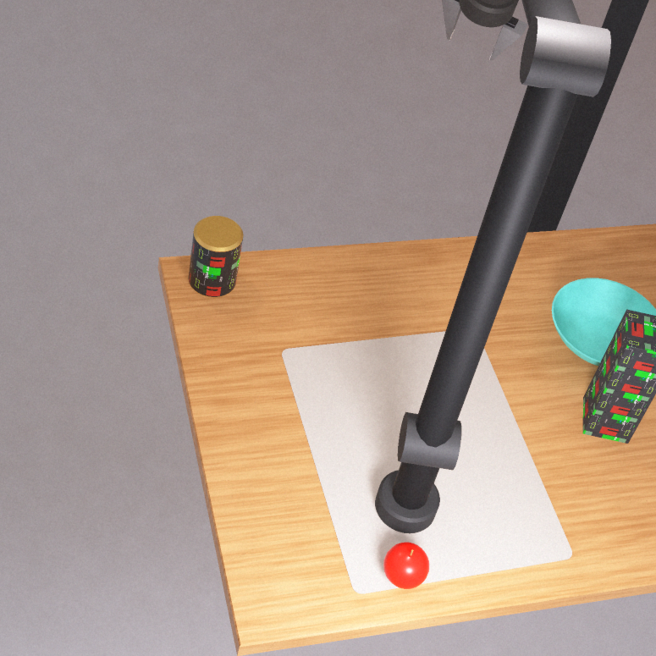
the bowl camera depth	2.1 meters.
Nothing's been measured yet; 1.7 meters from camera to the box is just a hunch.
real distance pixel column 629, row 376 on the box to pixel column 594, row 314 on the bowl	0.3 meters.
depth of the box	1.8 meters.
